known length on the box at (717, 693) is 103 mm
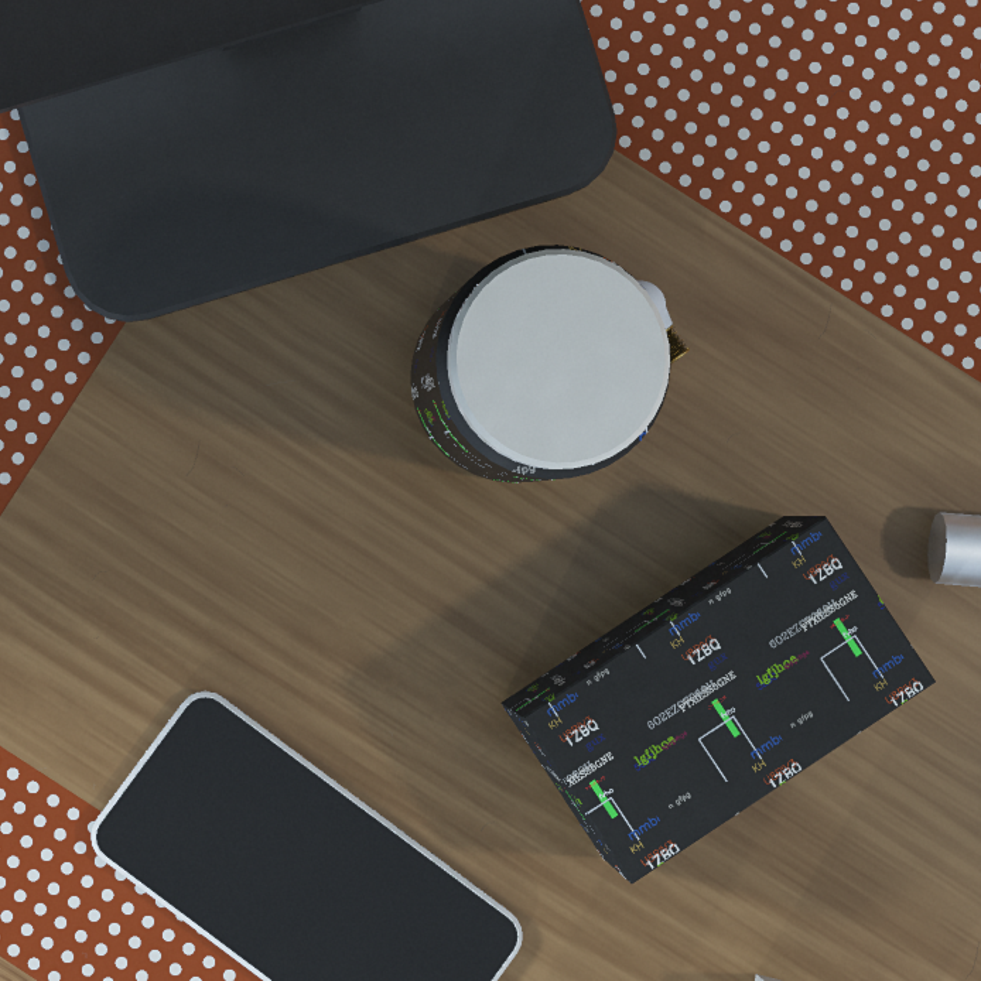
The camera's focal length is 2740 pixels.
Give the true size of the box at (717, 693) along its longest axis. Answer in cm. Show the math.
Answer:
True span ≈ 10.3 cm (your figure)
There's nothing to calculate: the length is 10.3 cm.
